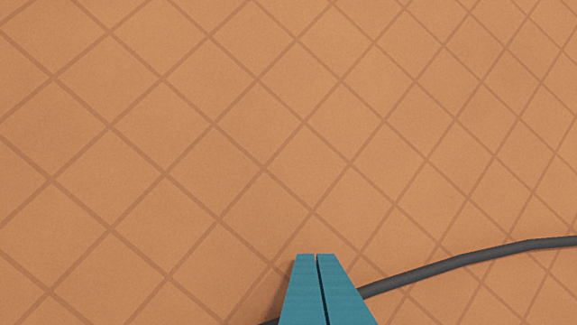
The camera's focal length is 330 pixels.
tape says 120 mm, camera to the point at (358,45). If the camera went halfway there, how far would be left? 60 mm
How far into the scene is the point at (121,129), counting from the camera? 97 mm
